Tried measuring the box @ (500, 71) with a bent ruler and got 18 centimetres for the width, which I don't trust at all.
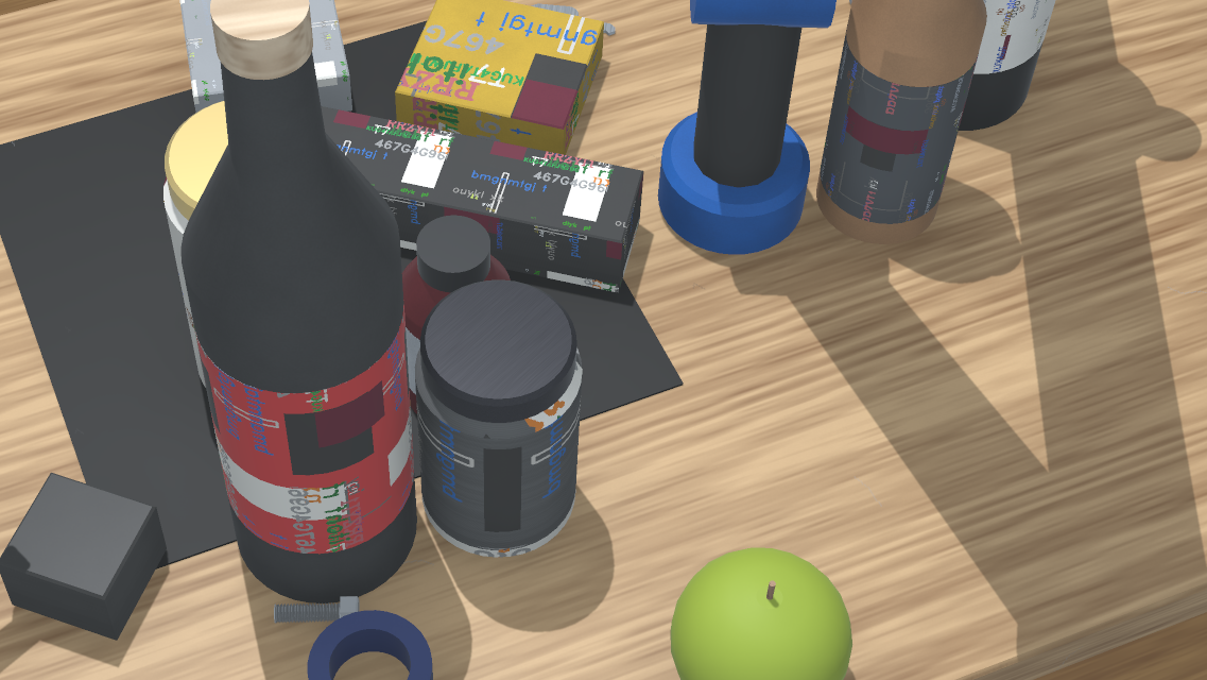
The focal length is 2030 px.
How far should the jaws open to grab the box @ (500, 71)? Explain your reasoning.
Depth: about 98.4 cm
Edge pixels: (413, 53), (589, 90)
Size in pixels = sqrt((589 - 413)^2 + (90 - 53)^2) = 180 px
Physical size = depth * size in pixels / focal length = 98.4 * 180 / 2030 = 8.7 cm
